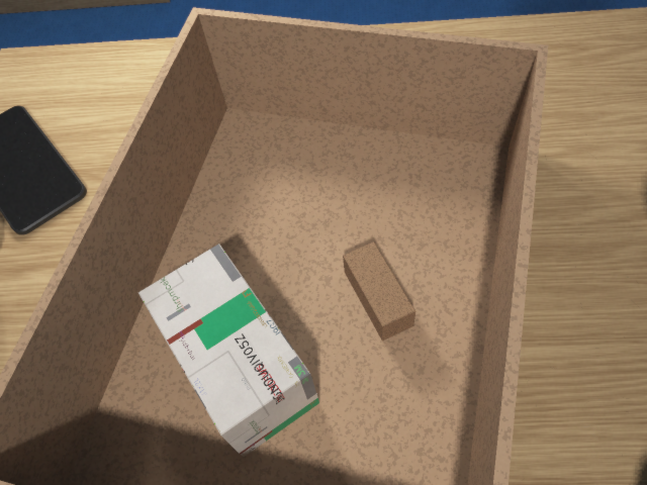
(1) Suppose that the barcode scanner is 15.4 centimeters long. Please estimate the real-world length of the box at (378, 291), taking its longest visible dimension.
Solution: 7.3 centimeters.
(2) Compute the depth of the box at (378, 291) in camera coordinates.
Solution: 46.1 centimeters.
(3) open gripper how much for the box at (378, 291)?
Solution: 3.4 centimeters.
